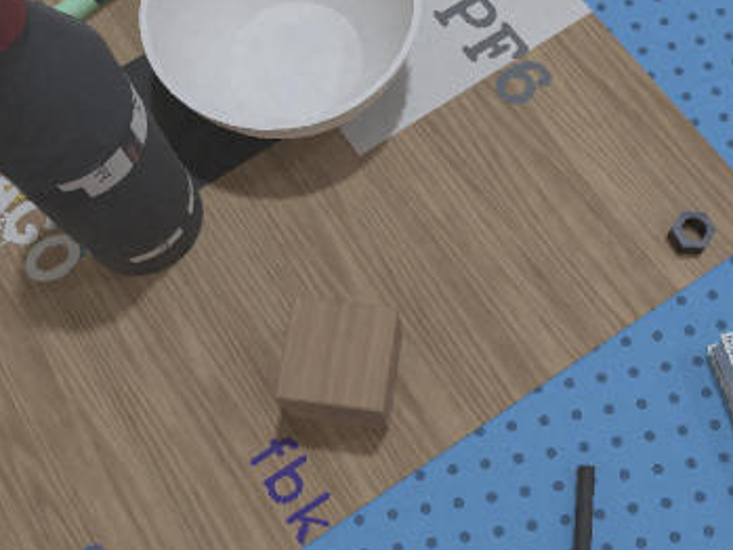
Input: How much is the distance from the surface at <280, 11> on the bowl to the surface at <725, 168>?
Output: 8.5 inches
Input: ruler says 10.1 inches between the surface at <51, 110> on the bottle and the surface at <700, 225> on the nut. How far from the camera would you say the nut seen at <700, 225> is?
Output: 13.7 inches
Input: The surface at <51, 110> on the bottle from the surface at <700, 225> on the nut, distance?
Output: 10.1 inches
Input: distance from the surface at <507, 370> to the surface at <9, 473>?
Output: 8.3 inches
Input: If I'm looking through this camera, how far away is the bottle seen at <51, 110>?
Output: 10.2 inches
